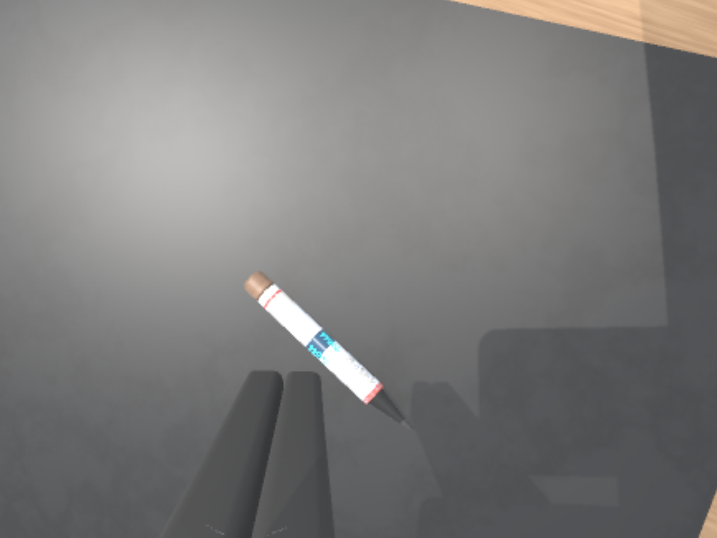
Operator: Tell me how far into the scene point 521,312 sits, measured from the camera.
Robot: 261 mm.
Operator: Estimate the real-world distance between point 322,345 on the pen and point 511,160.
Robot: 101 mm.
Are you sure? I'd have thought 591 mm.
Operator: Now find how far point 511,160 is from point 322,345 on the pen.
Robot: 101 mm.
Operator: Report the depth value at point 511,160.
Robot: 259 mm.
